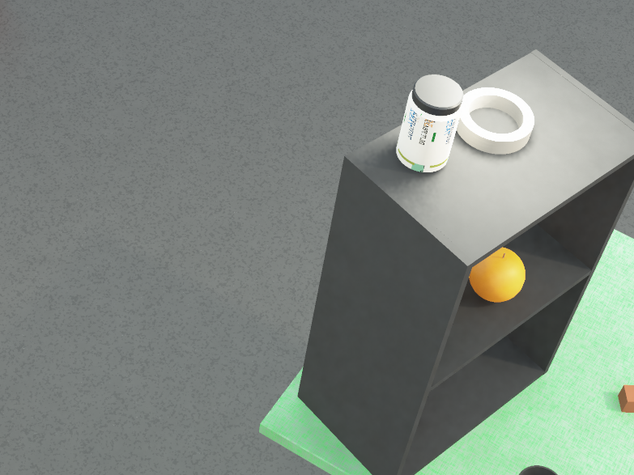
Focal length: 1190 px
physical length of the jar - 0.13 metres
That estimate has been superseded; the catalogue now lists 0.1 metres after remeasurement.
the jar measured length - 0.1 metres
